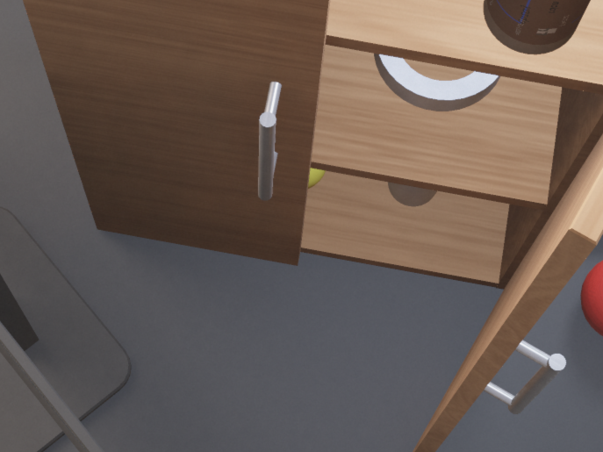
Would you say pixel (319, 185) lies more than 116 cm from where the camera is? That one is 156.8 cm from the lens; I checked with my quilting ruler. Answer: Yes.
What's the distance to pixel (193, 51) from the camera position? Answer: 106.9 cm.
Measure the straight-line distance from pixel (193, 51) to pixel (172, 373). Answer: 53.3 cm.
